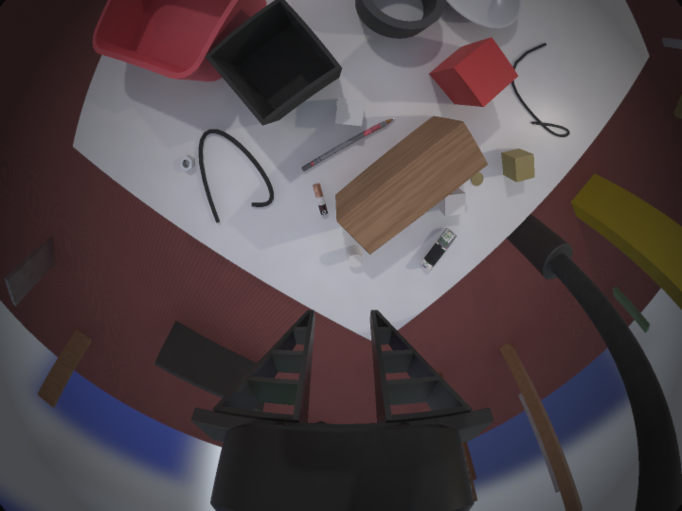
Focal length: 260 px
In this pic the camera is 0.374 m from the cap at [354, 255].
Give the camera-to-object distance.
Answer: 0.374 m.
